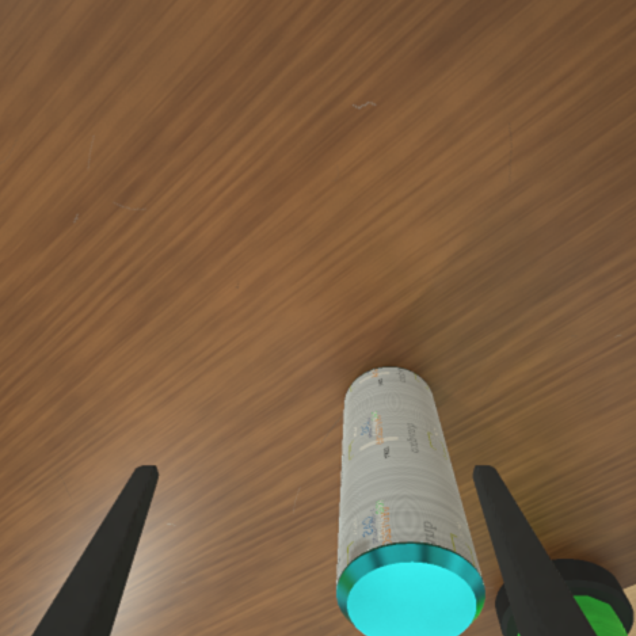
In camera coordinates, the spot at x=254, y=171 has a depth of 24.1 centimeters.
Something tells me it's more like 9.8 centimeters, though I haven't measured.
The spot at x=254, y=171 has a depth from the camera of 24.1 centimeters.
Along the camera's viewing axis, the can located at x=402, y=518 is 16.7 centimeters out.
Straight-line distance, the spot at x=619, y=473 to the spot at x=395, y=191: 22.8 centimeters.
